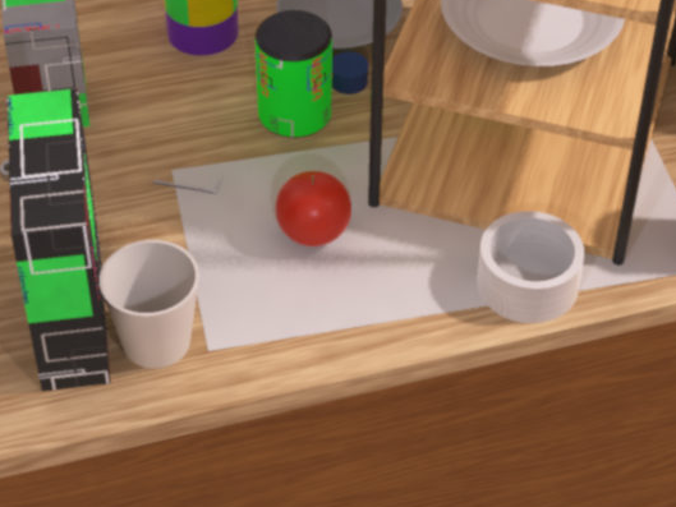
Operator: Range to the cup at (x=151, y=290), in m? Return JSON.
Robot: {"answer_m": 1.49}
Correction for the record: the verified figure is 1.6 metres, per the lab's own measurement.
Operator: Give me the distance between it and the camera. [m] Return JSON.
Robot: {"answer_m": 1.6}
